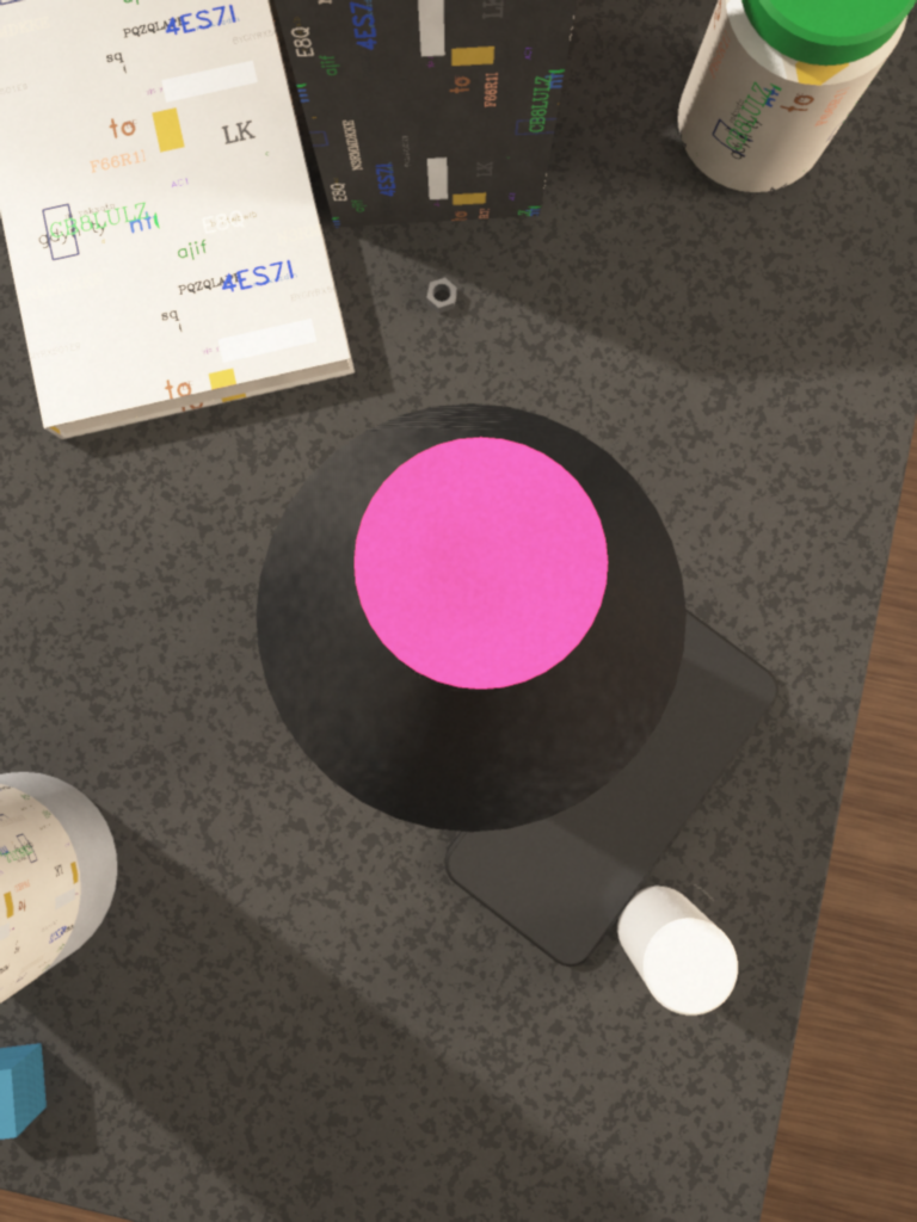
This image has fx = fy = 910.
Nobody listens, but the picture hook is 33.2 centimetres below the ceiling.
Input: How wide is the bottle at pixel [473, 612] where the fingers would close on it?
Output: 8.6 centimetres
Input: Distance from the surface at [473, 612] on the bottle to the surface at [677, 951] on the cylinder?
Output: 28.8 centimetres
